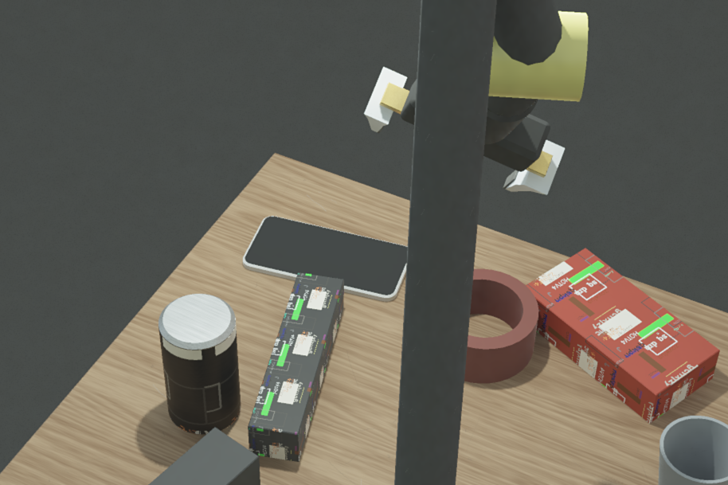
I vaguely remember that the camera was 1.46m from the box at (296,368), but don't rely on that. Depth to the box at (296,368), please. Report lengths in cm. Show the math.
Real span: about 5.0 cm
Endpoints: (270, 358), (323, 374)
Span in pixels = sqrt((323 - 270)^2 + (374 - 358)^2) = 55 px
Focal length: about 1540 px
Distance from the camera = focal length * real span / span in pixels = 1540 * 5.0 / 55 = 140.0 cm
